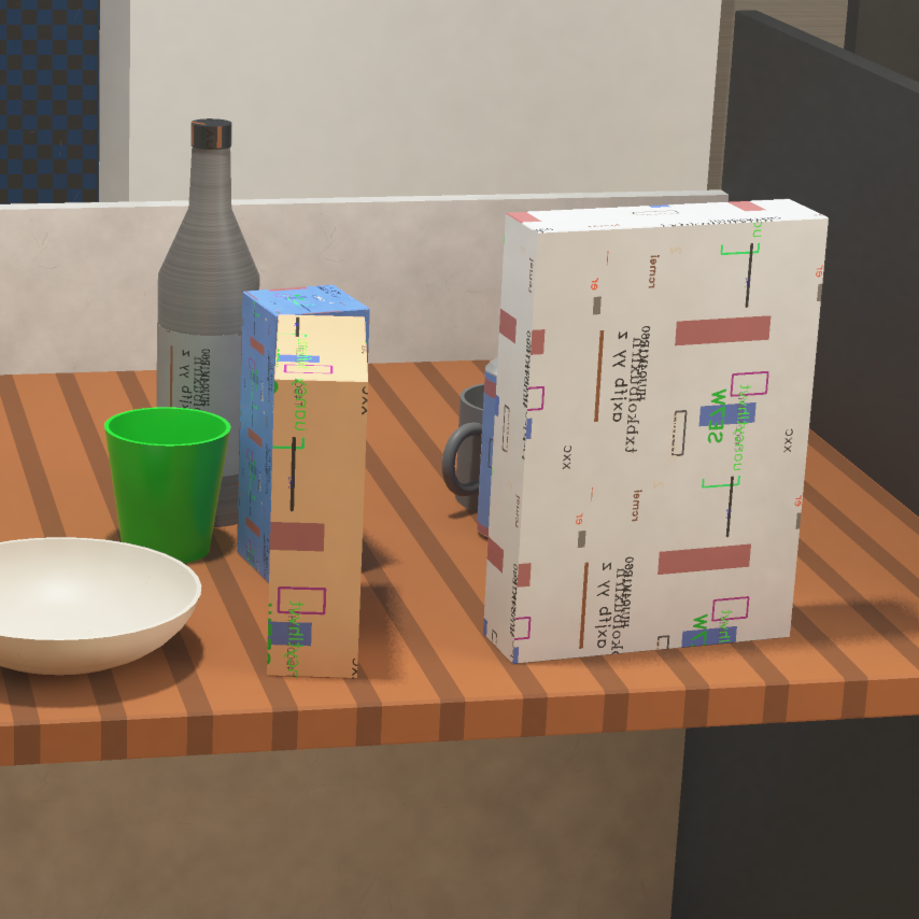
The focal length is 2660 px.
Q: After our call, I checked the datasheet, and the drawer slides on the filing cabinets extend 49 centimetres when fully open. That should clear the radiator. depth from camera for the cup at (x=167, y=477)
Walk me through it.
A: Physical span ≈ 7.8 cm
Opposite edges: (111, 473), (219, 491)
Apparent span = √((219 − 111)² + (491 − 473)²) = 109 px
Distance from the camera = focal length × physical span ÷ apparent span = 2660 × 7.8 ÷ 109 = 190.3 cm
